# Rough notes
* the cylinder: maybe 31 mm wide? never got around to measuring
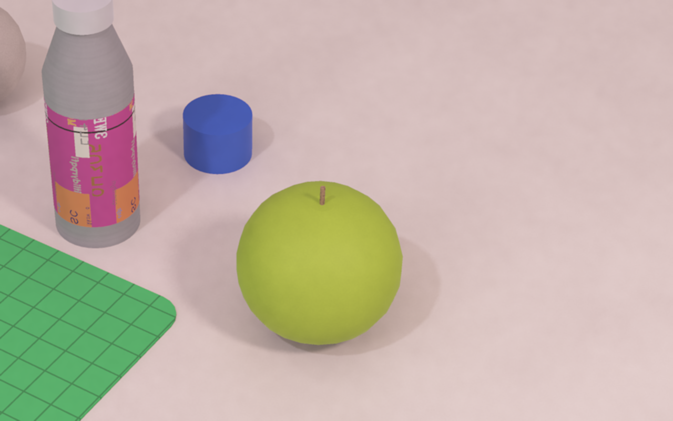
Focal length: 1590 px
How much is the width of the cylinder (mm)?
39 mm

